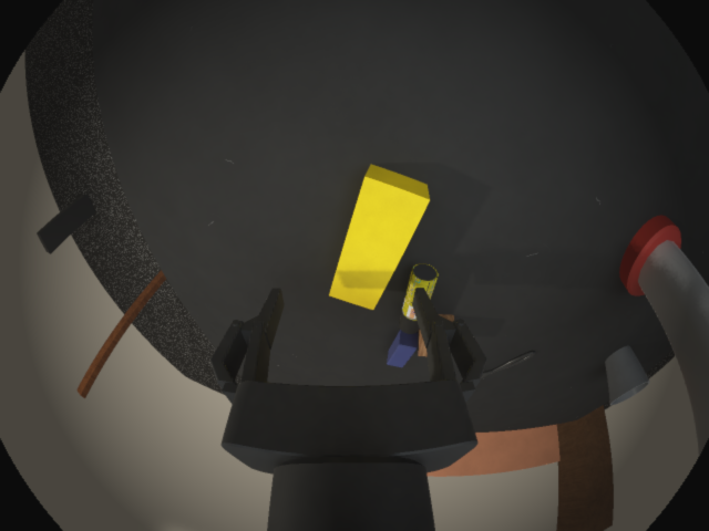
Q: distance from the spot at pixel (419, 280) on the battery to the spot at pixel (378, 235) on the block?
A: I'd say 5 cm.
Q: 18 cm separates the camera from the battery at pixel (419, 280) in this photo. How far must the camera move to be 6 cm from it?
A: It works out to 12 cm.
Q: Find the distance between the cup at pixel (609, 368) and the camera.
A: 22.1 cm from the camera.
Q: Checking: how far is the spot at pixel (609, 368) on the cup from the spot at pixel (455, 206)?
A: I get 42.1 cm.
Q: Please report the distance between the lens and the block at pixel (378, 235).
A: The camera is 15.6 cm from the block at pixel (378, 235).
